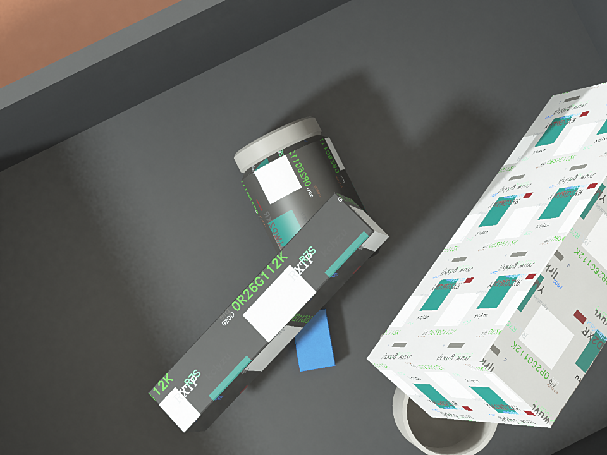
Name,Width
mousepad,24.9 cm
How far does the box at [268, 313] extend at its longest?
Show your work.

Distance: about 113.1 cm
Edges: (170, 416), (364, 211)
Span in pixels = sqrt((364 - 170)^2 + (416 - 211)^2) = 282 px
Focal length: about 1620 px
True span = distance * span in pixels / focal length = 113.1 * 282 / 1620 = 19.7 cm
